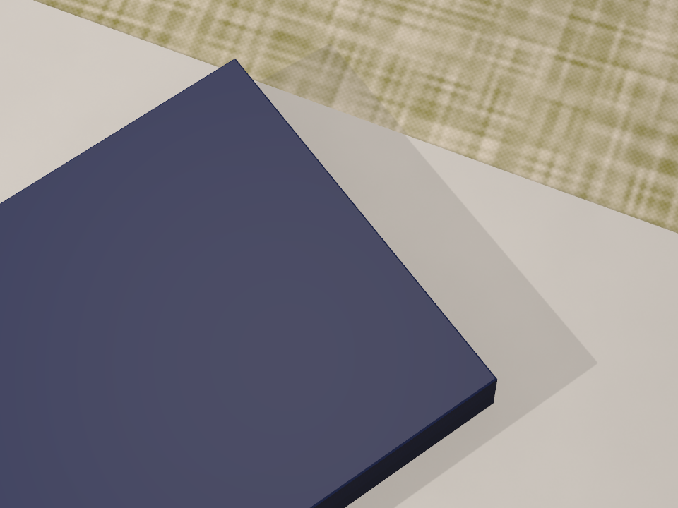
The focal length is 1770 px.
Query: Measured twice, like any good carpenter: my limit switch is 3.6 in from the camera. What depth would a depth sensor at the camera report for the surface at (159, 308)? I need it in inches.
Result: ~30.8 in
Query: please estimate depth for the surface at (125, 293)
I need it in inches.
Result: ~31 in
